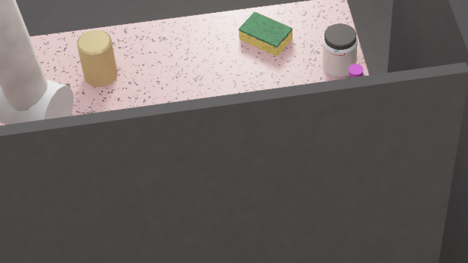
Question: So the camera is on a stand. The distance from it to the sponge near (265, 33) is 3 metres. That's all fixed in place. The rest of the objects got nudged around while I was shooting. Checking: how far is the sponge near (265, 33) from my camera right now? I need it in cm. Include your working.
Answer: Distance from the camera = 300.0 cm (given)
So the depth is 300.0 cm.
